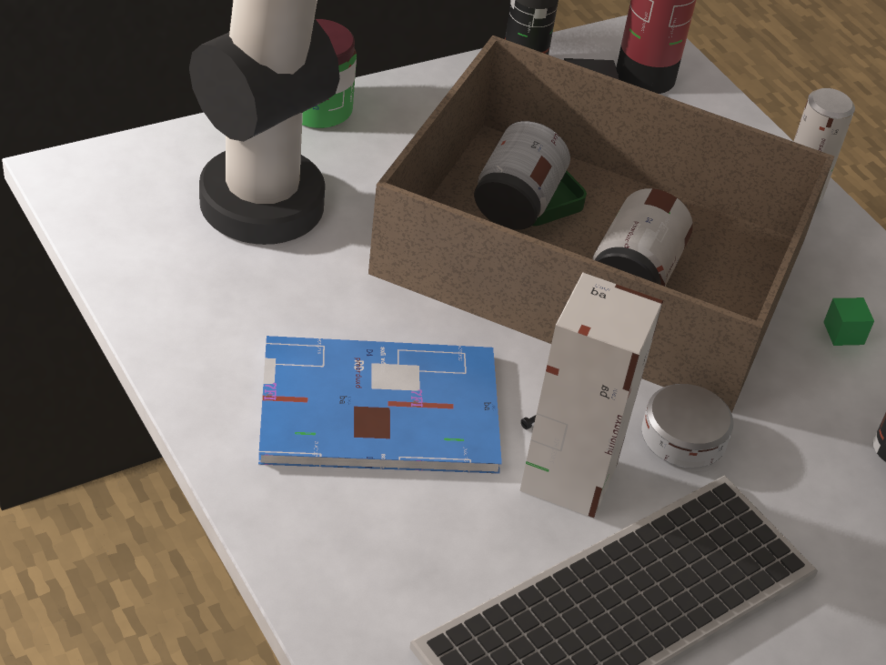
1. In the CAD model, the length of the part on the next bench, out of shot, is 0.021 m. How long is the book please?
~0.22 m
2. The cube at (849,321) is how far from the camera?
~1.61 m
